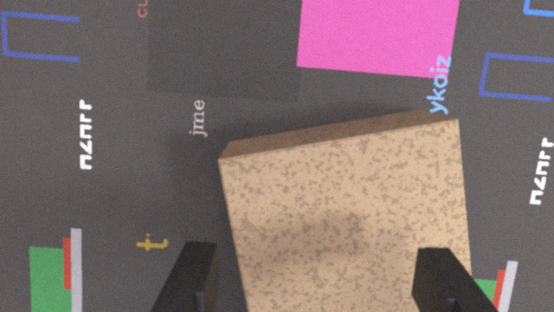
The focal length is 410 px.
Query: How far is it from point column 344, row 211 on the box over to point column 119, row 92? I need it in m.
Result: 0.098 m
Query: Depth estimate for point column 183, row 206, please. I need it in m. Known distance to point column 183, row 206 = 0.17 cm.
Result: That 0.17 cm doesn't fit this picture. I'd estimate 0.171 m.
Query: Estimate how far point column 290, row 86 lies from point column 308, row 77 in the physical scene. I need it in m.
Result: 0.008 m
